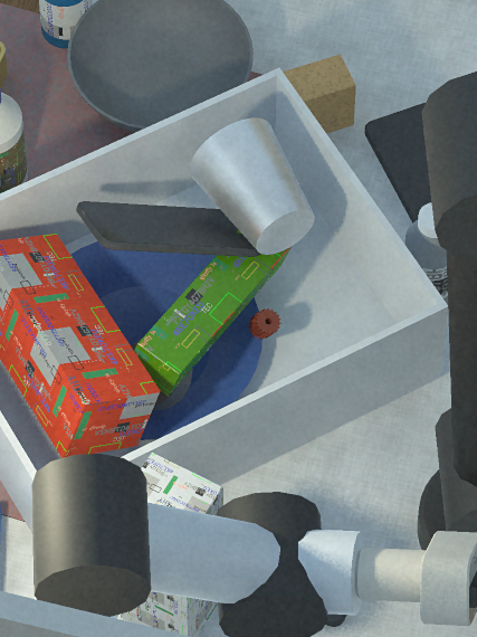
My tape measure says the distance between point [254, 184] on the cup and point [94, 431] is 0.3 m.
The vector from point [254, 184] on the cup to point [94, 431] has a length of 0.3 m.
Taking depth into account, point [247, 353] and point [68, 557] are 0.71 m apart.
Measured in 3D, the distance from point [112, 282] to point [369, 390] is 0.3 m.
